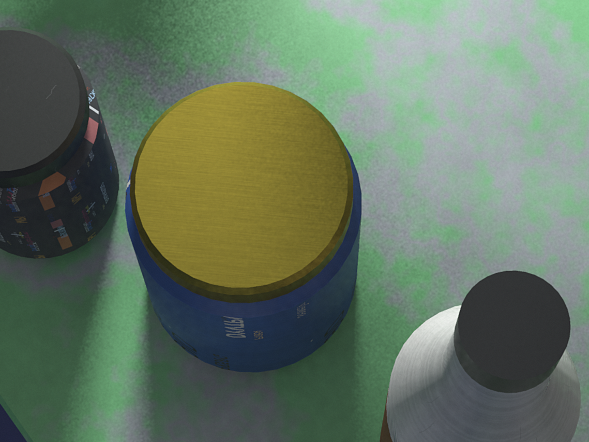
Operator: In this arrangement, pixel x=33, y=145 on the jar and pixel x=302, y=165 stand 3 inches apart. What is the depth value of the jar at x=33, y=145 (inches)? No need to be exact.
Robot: 21
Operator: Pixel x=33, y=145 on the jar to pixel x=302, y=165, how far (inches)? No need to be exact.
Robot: 3
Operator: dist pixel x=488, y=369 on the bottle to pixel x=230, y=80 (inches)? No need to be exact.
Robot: 9
